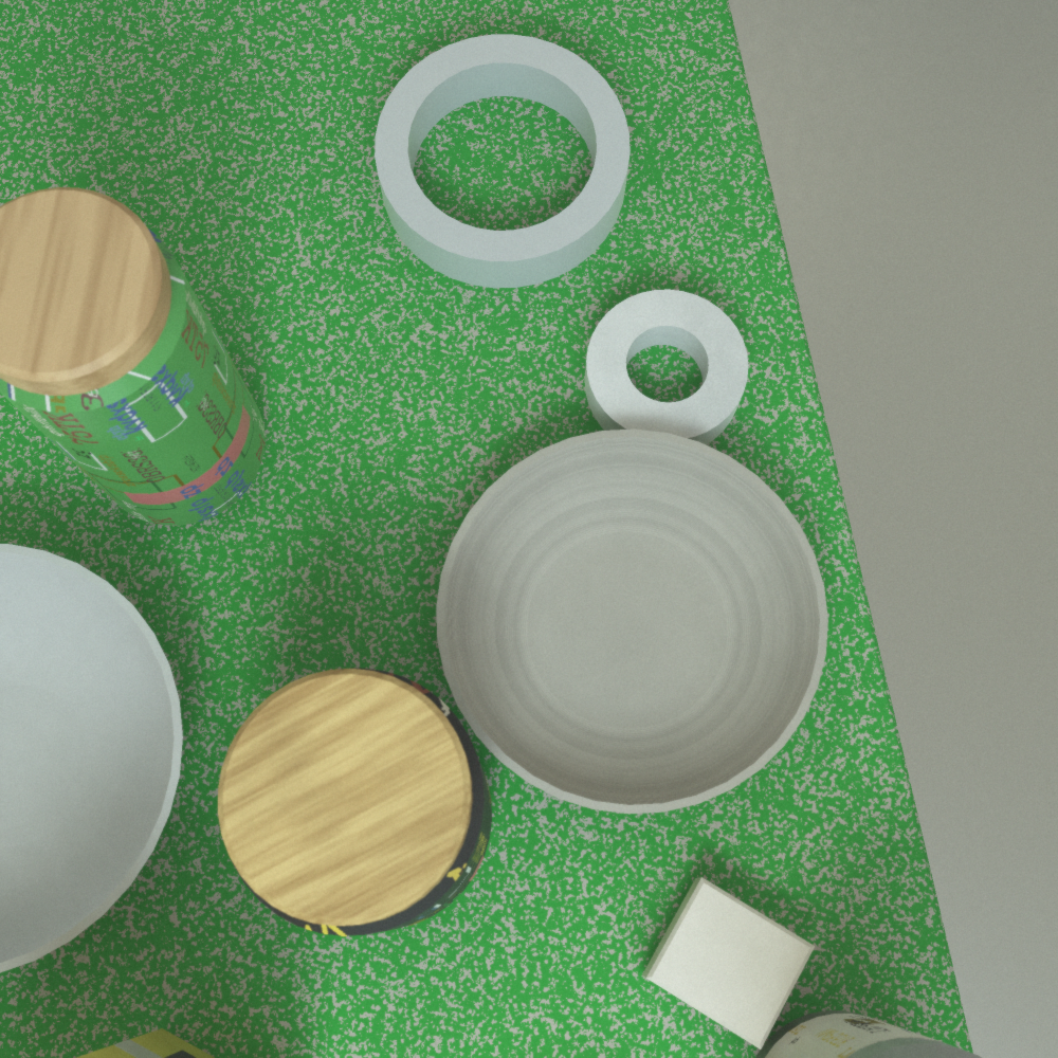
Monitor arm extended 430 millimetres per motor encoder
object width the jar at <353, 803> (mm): 79
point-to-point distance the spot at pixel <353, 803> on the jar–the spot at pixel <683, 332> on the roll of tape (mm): 237
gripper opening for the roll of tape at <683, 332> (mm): 63
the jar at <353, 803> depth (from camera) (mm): 394
